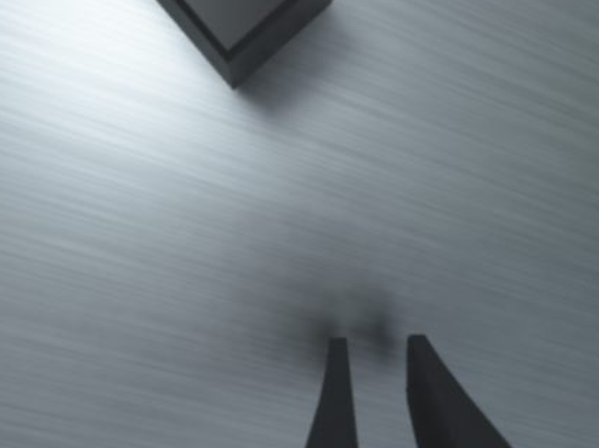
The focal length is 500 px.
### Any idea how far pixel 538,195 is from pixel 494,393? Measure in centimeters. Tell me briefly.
The 3D distance between pixel 538,195 and pixel 494,393 comes to 5 cm.

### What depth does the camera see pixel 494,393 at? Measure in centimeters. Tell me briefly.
In camera coordinates, pixel 494,393 has a depth of 12 cm.

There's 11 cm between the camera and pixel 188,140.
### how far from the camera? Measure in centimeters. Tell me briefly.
Measured from the camera, pixel 188,140 is 11 cm away.

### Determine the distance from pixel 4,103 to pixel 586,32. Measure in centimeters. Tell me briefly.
The segment joining pixel 4,103 and pixel 586,32 has a length of 13 cm.

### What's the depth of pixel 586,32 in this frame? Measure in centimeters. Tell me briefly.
In camera coordinates, pixel 586,32 has a depth of 12 cm.

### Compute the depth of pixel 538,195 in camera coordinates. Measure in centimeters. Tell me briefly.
Measured from the camera, pixel 538,195 is 12 cm away.

